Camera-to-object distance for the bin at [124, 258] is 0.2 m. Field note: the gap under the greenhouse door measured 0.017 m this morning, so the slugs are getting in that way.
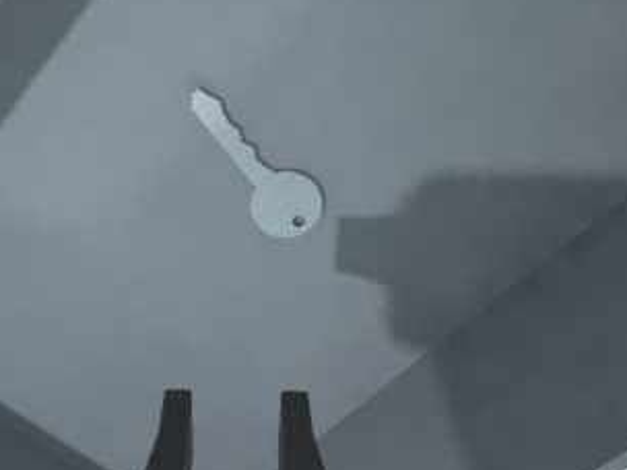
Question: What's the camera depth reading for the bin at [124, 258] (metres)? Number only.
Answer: 0.2

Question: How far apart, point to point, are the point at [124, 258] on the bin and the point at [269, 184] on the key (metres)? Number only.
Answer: 0.05

